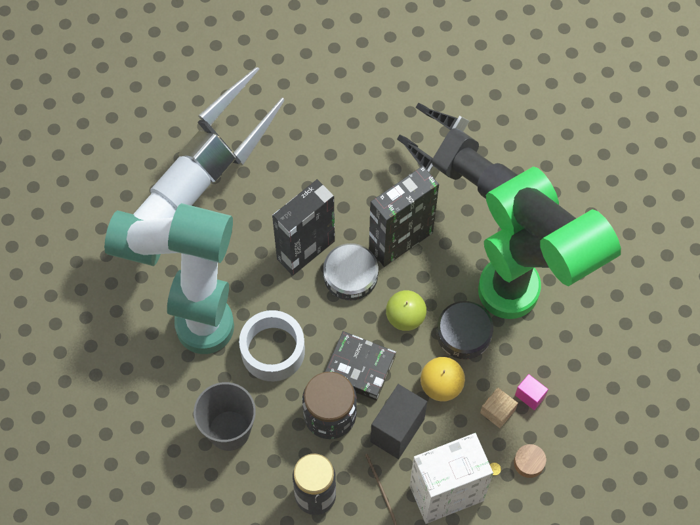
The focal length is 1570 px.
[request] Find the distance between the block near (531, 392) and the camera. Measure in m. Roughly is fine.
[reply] 2.3 metres
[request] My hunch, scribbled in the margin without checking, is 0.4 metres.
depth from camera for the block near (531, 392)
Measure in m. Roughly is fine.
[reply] 2.3 metres
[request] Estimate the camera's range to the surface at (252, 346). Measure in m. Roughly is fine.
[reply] 2.4 metres
